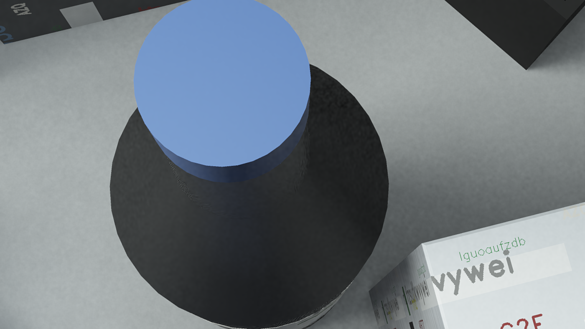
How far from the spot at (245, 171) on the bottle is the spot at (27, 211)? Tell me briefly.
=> I'd say 31.5 centimeters.
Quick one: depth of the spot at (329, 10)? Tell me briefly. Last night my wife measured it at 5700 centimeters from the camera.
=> I think there's been a mix-up: it looks like 50.2 centimeters, not 5700 centimeters.
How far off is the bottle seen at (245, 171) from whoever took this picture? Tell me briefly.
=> 19.1 centimeters or so.
